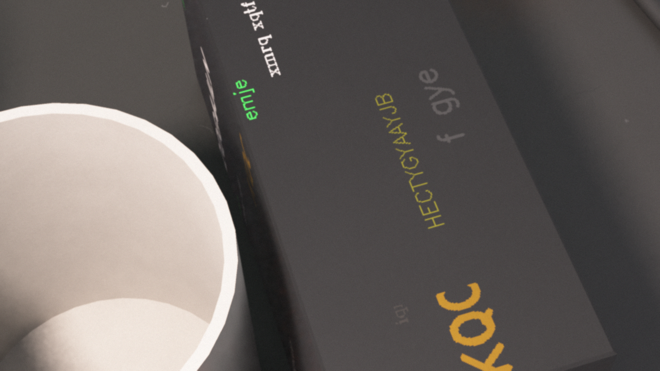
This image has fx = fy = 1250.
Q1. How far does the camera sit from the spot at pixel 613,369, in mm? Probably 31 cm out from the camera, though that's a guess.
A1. Around 380 millimetres.

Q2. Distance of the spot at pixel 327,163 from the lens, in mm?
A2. Around 309 millimetres.

